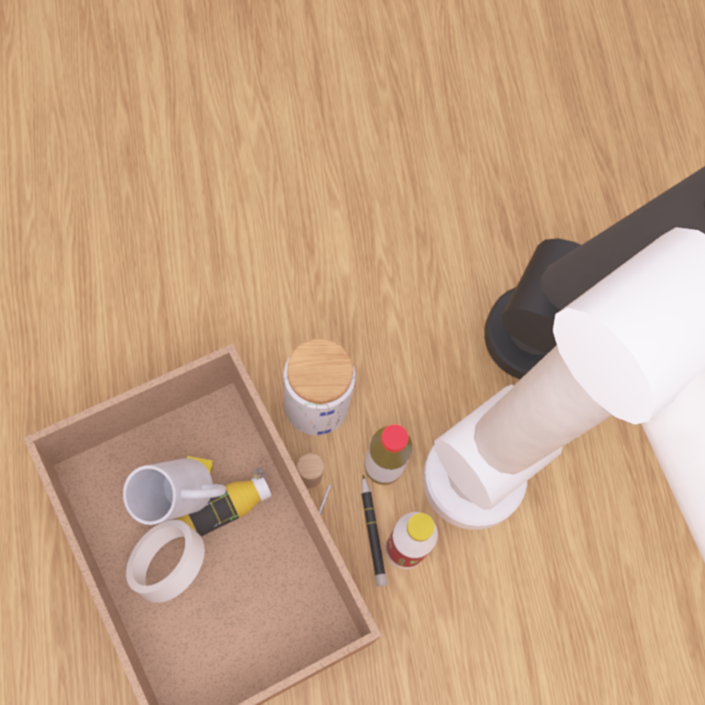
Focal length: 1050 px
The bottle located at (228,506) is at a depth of 126cm.
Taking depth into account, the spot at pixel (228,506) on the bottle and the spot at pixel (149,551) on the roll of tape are 11cm apart.
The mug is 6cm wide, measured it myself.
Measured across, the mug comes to 6cm.
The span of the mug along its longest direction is 10cm.
